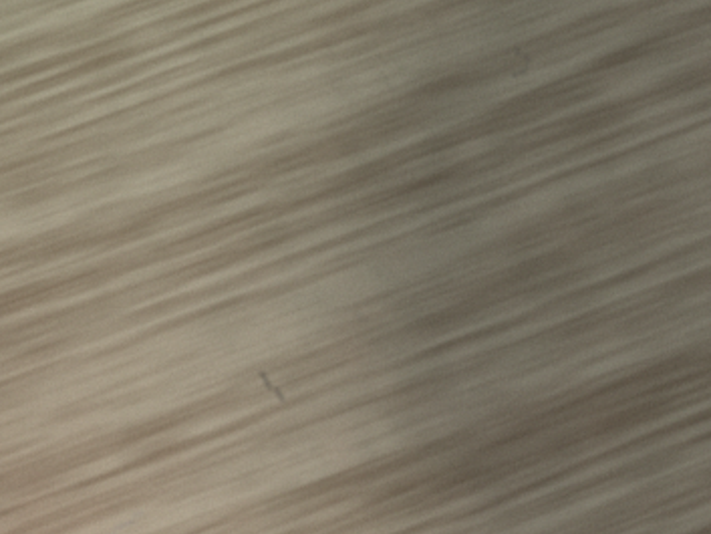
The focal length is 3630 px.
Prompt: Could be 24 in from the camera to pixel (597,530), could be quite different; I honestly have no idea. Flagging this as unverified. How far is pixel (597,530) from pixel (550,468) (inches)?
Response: 0.4 in.

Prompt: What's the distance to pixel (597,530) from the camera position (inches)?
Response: 17.3 in.

